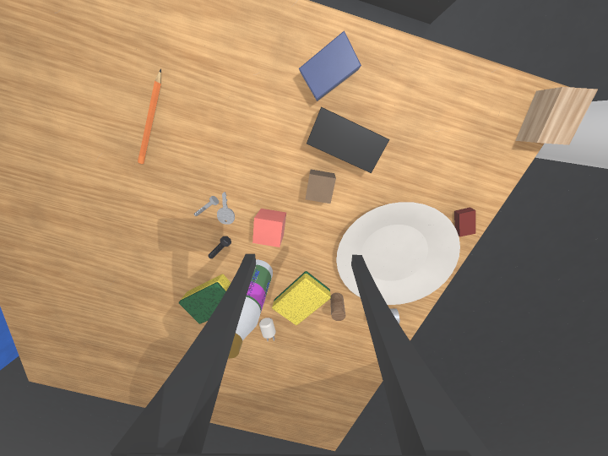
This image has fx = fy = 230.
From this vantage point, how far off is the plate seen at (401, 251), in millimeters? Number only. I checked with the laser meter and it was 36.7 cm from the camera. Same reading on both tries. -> 367
